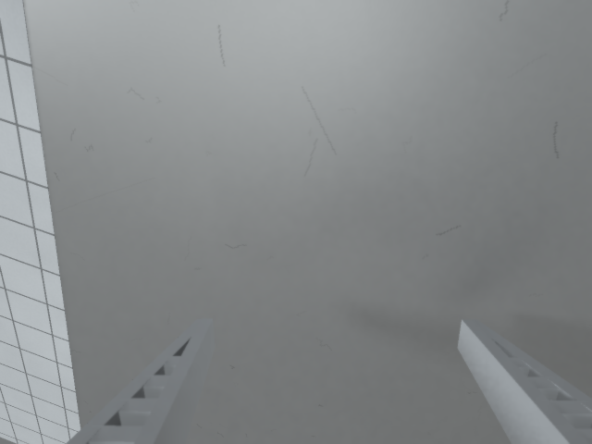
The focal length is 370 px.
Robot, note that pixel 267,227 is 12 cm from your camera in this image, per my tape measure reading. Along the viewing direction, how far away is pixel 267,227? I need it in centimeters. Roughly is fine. 12 cm
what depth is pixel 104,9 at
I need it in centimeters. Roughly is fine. 10 cm
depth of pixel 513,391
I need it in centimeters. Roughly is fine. 8 cm
